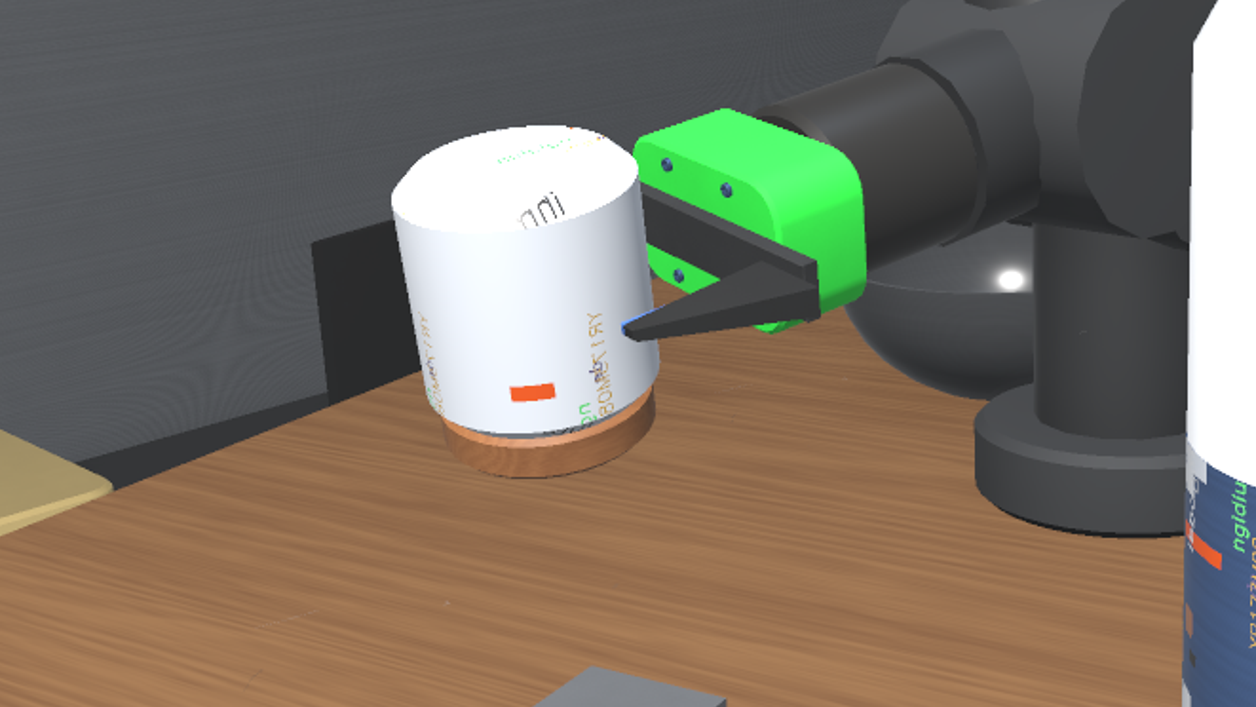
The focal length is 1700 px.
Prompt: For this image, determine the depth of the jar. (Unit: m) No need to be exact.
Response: 0.51 meters.

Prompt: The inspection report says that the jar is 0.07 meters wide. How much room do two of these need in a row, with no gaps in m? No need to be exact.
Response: 0.14 meters.

